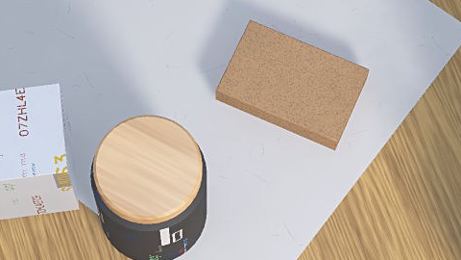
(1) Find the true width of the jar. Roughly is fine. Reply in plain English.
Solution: roughly 8cm
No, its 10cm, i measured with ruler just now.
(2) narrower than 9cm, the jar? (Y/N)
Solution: N
